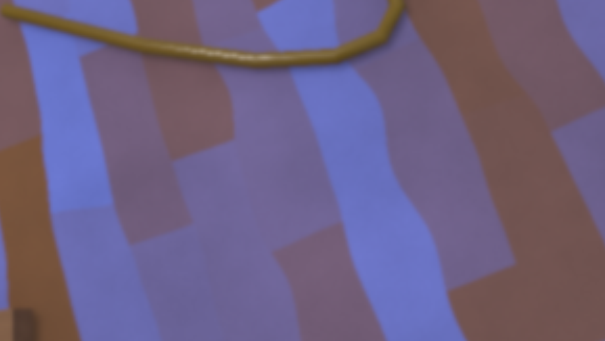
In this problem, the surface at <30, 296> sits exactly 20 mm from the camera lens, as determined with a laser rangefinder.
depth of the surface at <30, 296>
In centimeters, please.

About 19.6cm, going by the photo. Is 20 mm a typo?

